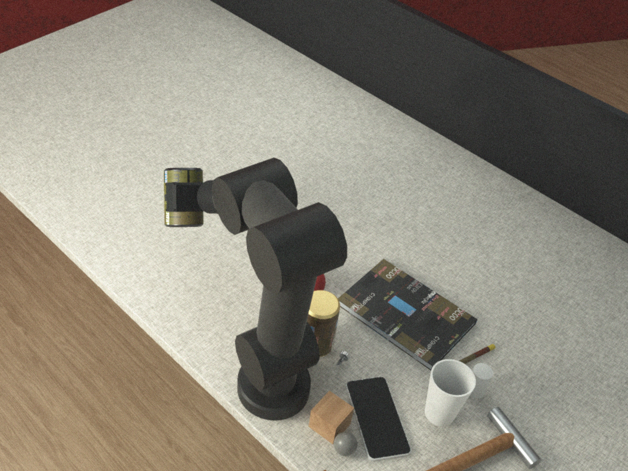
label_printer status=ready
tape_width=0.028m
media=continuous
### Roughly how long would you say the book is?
around 0.2m

